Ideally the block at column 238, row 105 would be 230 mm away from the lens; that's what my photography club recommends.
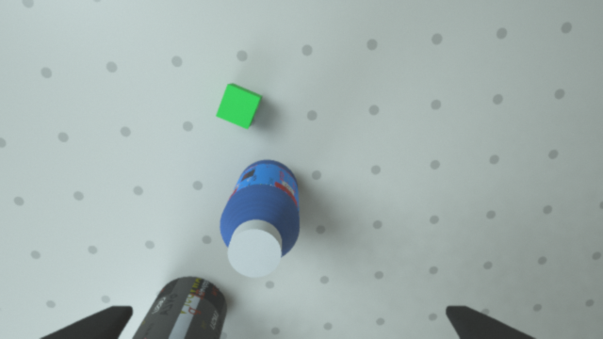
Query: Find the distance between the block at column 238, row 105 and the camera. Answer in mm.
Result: 270 mm.
